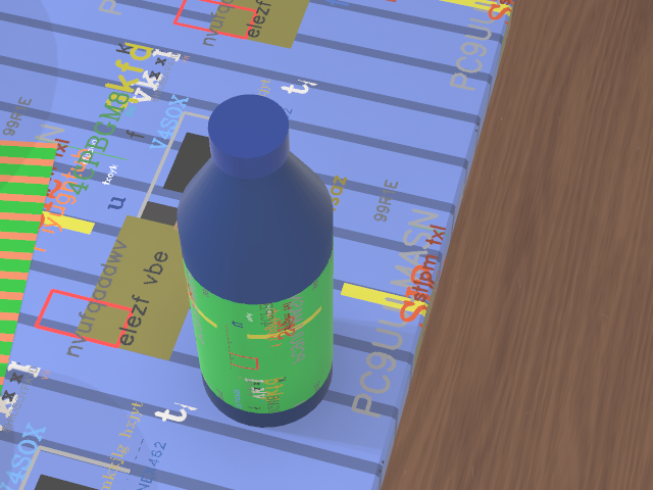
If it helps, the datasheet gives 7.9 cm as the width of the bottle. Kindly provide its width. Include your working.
True span = 7.9 cm (given)
So the width is 7.9 cm.
